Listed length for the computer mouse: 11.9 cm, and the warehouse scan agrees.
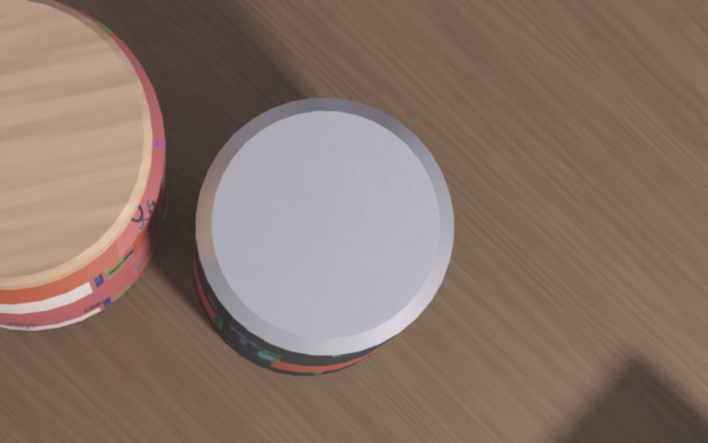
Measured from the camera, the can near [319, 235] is 68 cm away.
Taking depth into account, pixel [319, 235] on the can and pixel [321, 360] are 4 cm apart.
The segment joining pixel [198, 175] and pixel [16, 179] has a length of 14 cm.
